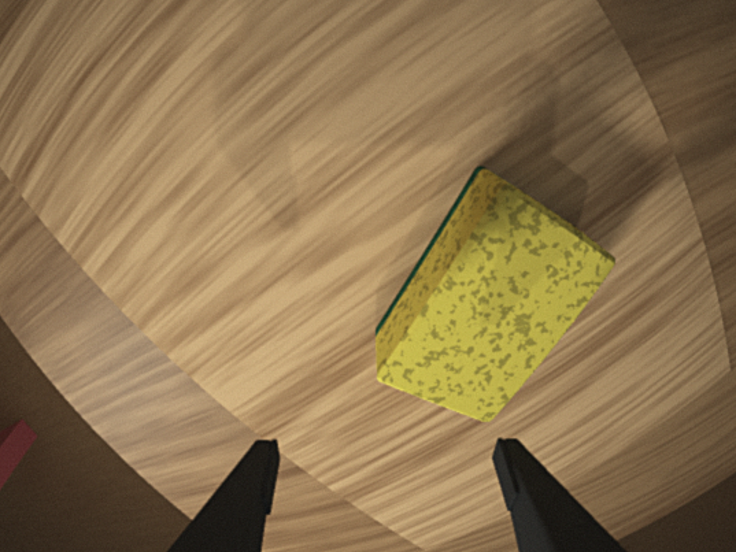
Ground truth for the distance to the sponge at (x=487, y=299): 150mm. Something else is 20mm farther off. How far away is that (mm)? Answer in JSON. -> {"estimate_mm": 170}
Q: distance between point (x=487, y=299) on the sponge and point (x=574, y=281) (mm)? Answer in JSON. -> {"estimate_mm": 35}
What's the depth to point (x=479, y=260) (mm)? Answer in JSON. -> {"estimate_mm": 144}
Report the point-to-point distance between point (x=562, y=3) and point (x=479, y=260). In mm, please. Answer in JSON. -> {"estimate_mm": 113}
